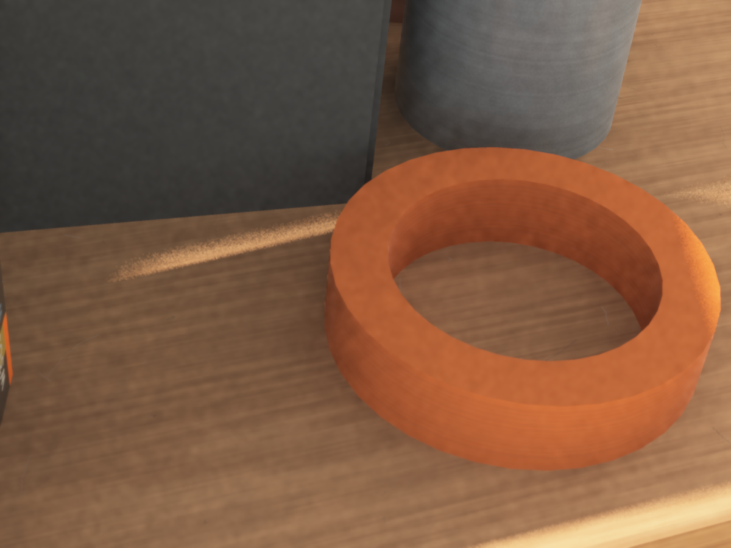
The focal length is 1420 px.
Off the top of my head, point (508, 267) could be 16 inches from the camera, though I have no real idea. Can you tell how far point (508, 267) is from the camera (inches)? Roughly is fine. 17
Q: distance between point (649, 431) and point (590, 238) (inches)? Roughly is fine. 3
